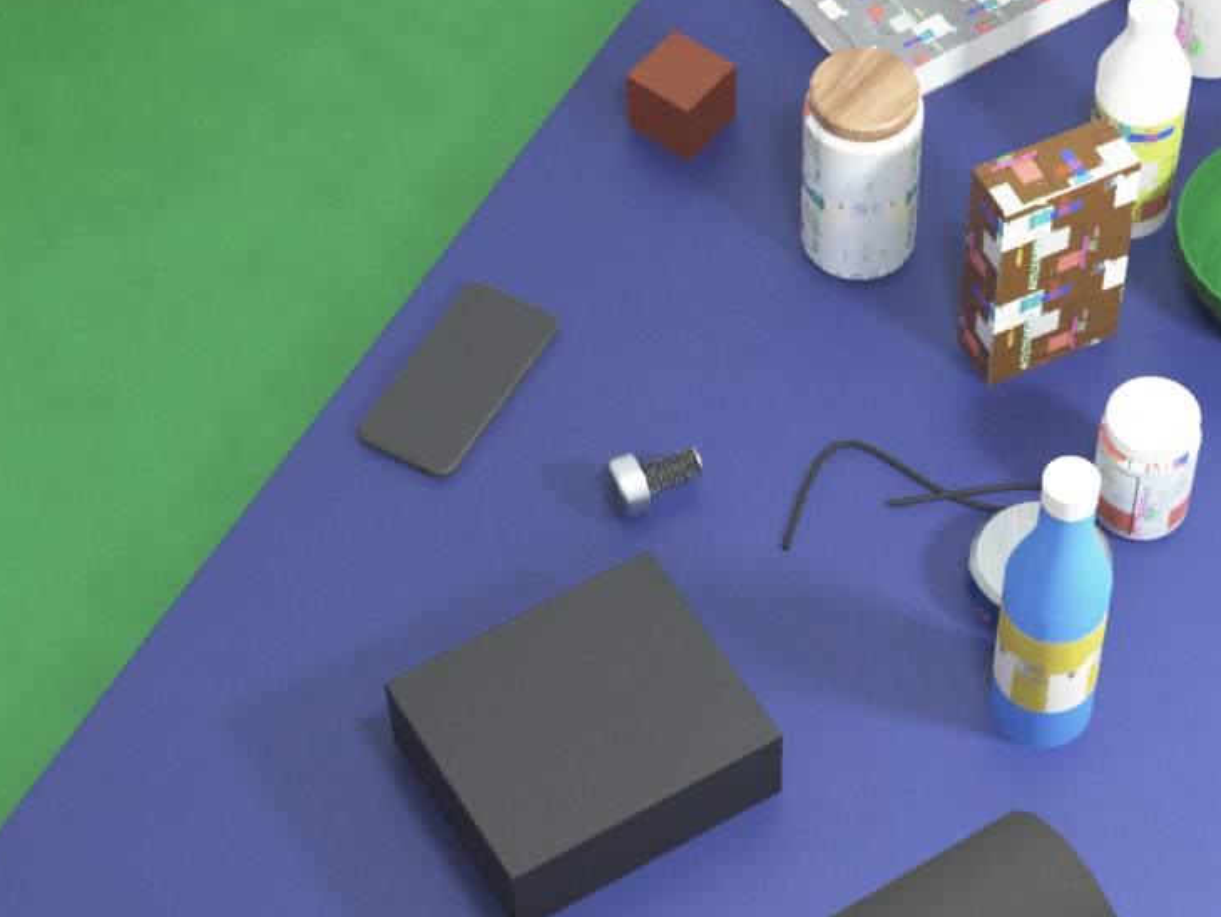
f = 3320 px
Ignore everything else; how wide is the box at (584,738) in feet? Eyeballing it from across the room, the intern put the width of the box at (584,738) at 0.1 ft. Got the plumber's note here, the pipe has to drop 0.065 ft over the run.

0.6 ft

